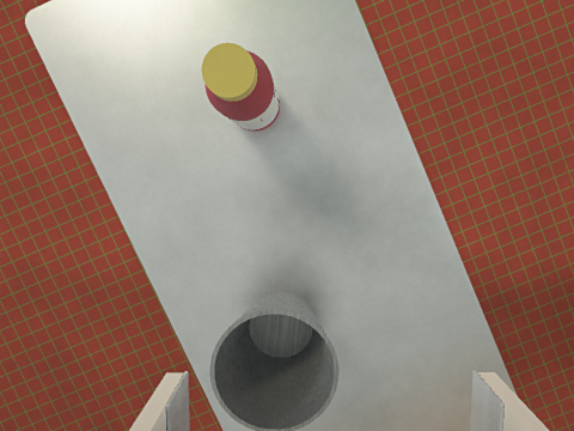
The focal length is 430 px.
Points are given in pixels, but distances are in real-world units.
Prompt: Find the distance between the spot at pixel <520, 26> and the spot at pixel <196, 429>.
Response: 18.1 inches

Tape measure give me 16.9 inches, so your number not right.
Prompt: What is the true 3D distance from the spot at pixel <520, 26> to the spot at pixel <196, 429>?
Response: 16.9 inches

